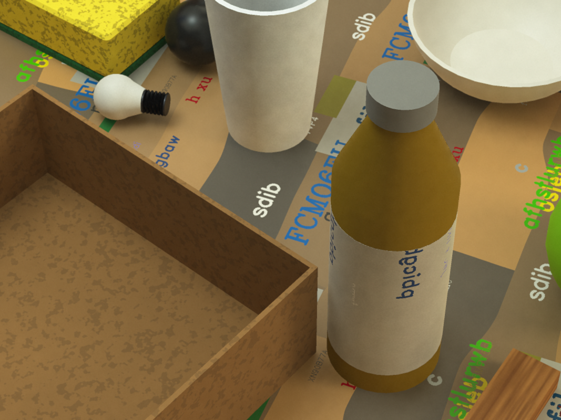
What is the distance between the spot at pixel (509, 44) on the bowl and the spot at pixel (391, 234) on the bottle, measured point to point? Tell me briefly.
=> Around 28.9 cm, point to point.
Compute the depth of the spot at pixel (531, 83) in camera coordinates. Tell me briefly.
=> Maybe 80.5 cm.
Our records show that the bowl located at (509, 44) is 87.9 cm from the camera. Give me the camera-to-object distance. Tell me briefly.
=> Using the given value, 87.9 cm.
